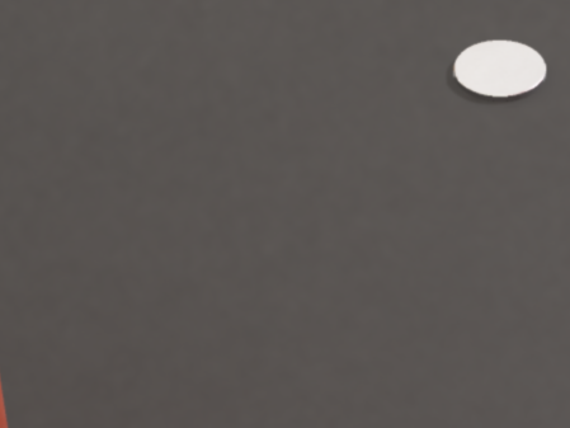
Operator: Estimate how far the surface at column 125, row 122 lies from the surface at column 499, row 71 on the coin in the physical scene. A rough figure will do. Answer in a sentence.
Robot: In the real scene, the surface at column 499, row 71 on the coin and the surface at column 125, row 122 are separated by 9 cm, point to point.
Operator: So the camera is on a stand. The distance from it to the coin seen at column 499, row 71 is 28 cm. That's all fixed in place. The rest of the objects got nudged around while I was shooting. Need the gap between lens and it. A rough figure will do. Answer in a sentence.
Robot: The camera is separated from the coin seen at column 499, row 71 by 28 cm.
